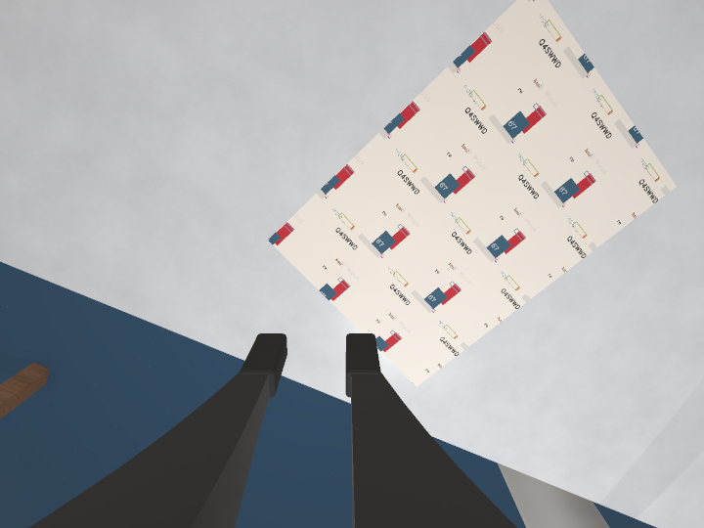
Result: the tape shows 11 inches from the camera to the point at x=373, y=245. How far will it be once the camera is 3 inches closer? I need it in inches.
8 inches
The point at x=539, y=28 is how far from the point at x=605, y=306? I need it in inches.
7.7 inches
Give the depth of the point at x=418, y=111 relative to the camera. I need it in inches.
10 inches
